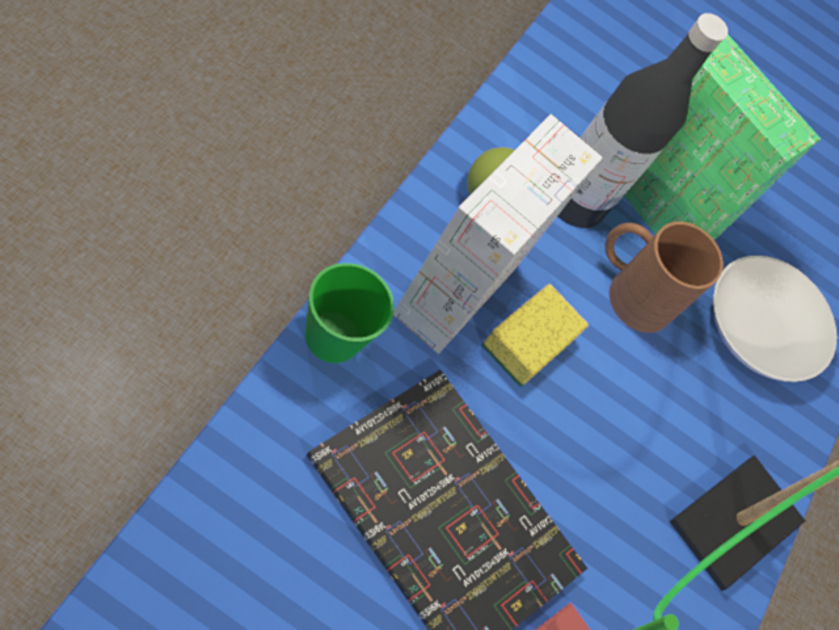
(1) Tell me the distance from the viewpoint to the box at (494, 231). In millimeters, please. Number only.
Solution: 960
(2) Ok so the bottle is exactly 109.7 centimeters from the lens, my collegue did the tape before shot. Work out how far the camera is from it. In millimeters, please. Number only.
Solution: 1097
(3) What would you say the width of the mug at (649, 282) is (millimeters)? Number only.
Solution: 113
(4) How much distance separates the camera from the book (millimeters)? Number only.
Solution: 1051
